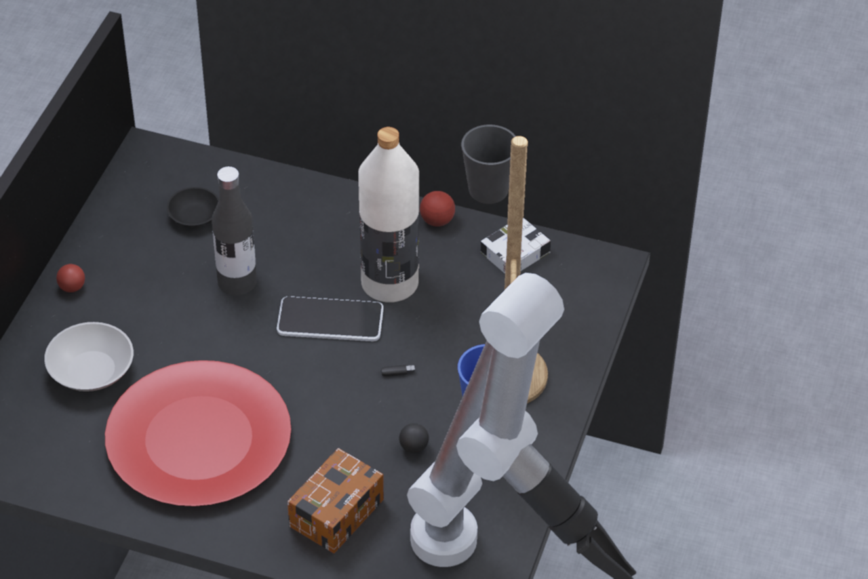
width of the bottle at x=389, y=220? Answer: 0.09 m
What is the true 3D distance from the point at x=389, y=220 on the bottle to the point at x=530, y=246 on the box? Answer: 0.28 m
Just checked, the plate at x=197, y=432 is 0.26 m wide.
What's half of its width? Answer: 0.13 m
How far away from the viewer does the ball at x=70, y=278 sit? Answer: 3.32 m
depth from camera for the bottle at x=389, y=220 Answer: 3.21 m
